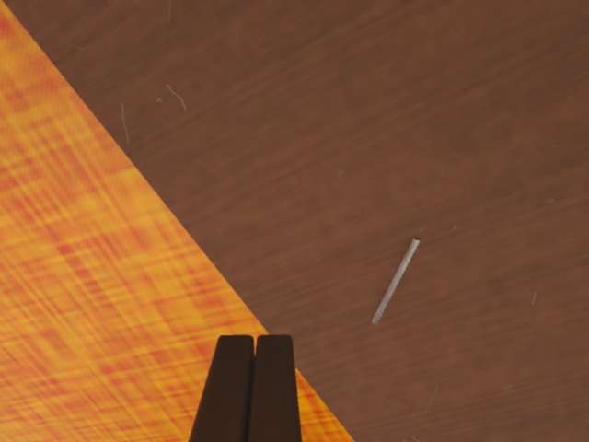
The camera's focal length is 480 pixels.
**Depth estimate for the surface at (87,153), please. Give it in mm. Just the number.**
217

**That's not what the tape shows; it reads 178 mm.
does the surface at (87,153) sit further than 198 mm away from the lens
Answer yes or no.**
no

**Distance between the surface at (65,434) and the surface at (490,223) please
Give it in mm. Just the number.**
264

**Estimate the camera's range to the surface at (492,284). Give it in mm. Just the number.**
192

